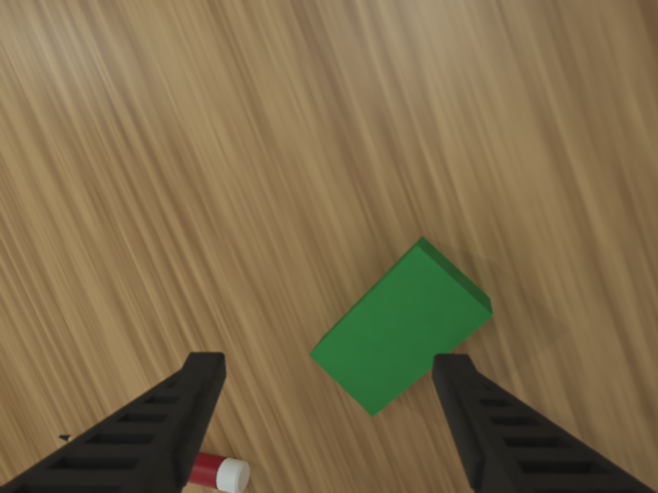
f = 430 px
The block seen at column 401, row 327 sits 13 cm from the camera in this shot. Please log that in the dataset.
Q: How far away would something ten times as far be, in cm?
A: 130 cm
